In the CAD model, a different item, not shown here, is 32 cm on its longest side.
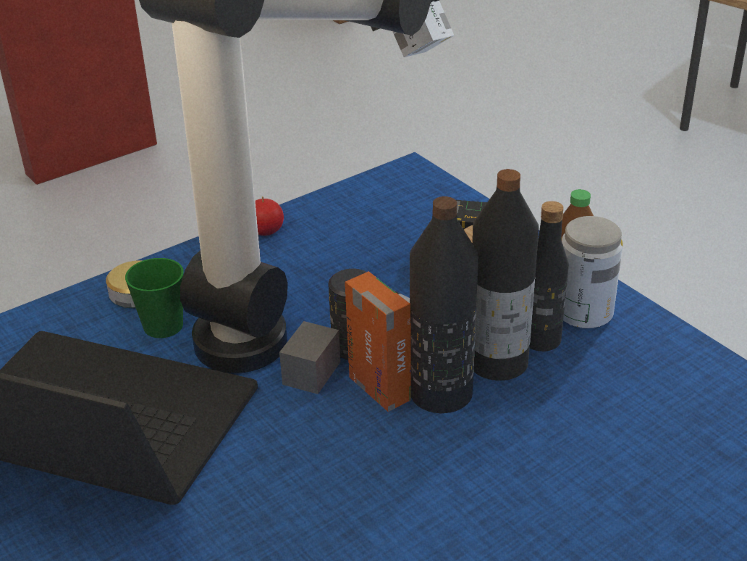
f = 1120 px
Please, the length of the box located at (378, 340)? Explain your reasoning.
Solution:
Distance from the camera ≈ 150.6 cm
Opposite edges: (376, 278), (382, 407)
Apparent span = √((382 − 376)² + (407 − 278)²) = 129 px
Physical span = distance from the camera × apparent span ÷ focal length = 150.6 × 129 ÷ 1120 = 17.3 cm
